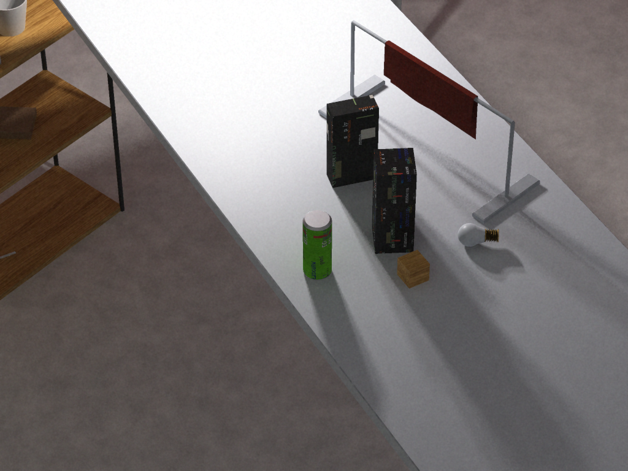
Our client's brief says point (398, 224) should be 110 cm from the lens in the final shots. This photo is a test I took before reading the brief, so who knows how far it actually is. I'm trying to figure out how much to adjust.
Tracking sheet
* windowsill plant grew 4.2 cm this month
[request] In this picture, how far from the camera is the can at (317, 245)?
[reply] 374 cm
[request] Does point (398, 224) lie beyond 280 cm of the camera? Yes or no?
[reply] yes
